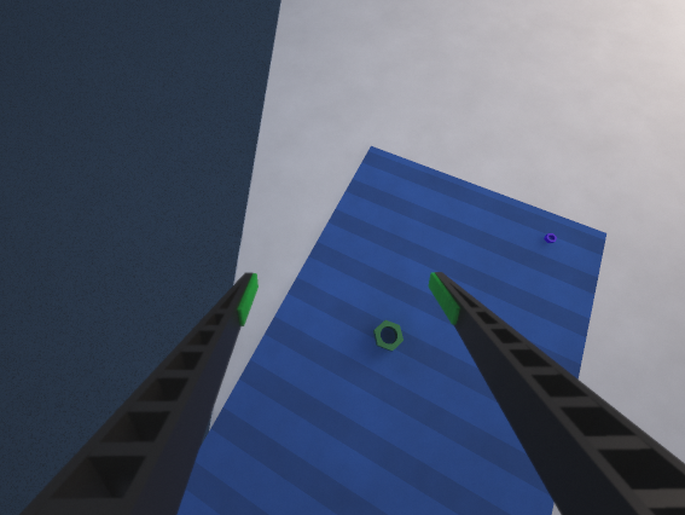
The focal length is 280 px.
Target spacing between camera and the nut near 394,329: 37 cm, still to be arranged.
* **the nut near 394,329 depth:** 28.8 cm.
